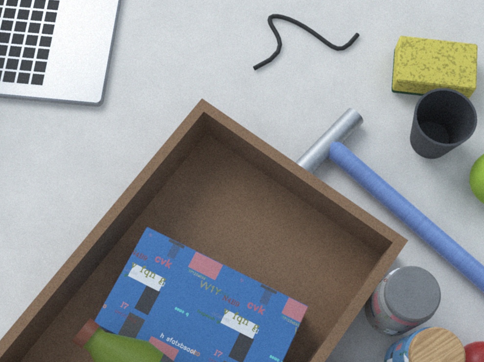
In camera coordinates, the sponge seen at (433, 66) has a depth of 95cm.
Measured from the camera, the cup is 96cm away.
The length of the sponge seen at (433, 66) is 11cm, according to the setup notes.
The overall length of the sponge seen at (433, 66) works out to 11cm.
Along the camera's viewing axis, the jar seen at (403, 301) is 79cm out.
